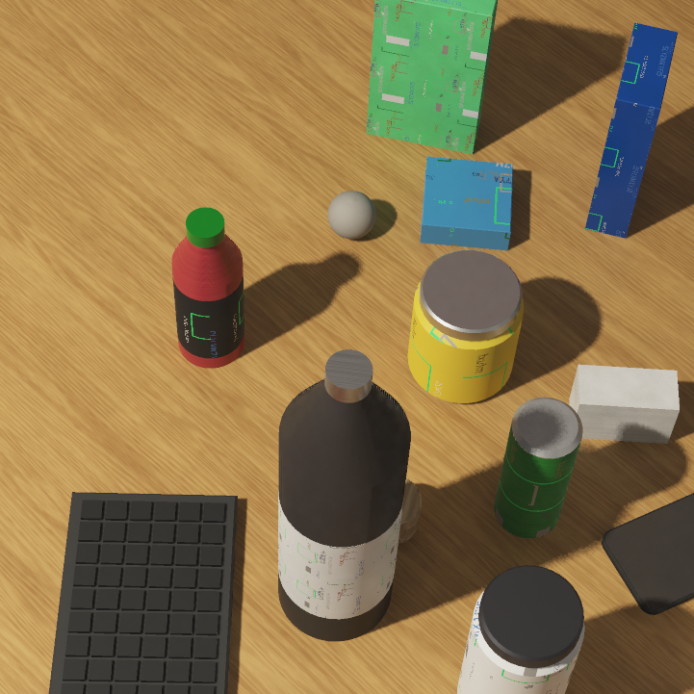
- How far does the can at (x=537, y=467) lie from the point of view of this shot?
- 127 cm
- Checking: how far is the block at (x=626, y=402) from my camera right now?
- 138 cm
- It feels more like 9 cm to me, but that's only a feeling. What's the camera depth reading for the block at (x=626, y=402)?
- 138 cm
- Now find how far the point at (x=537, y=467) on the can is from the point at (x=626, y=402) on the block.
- 14 cm
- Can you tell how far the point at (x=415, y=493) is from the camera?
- 135 cm
